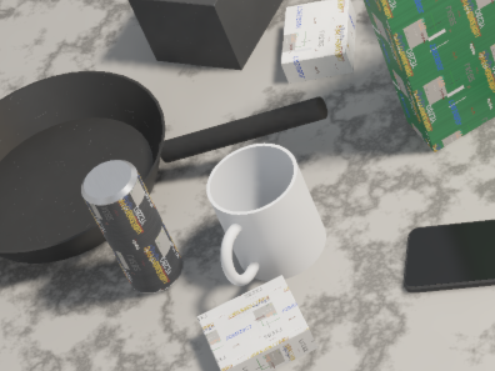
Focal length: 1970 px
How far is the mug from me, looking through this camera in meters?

1.74

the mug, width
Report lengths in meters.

0.08

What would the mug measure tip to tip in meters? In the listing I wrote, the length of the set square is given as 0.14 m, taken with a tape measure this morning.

0.12

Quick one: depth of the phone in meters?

1.73

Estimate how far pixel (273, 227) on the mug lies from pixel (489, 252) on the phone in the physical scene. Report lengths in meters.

0.19

